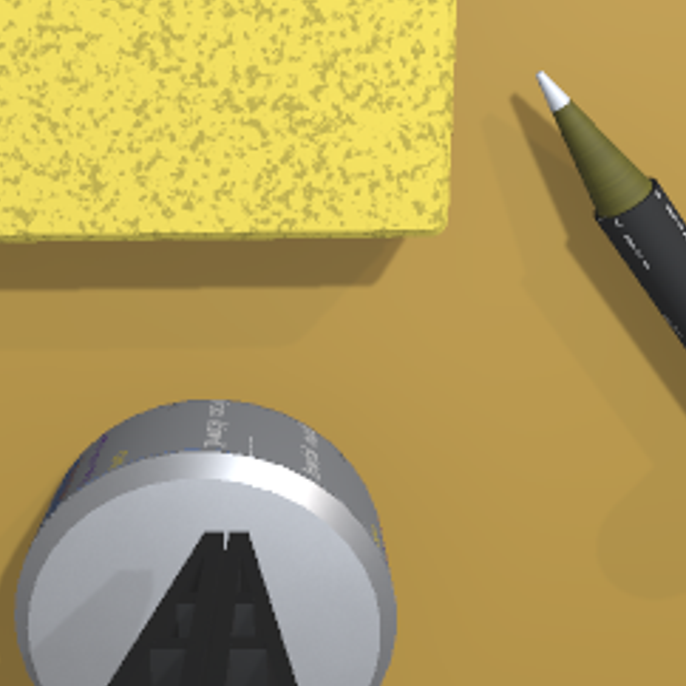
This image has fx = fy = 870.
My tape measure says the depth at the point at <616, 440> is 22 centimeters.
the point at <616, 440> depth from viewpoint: 22 centimeters.
